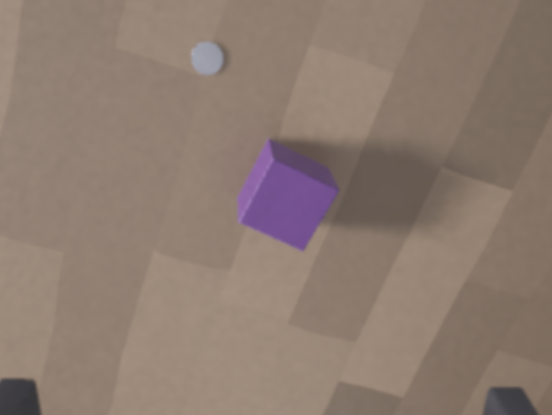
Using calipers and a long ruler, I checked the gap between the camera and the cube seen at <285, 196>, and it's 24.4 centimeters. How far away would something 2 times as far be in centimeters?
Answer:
48.8
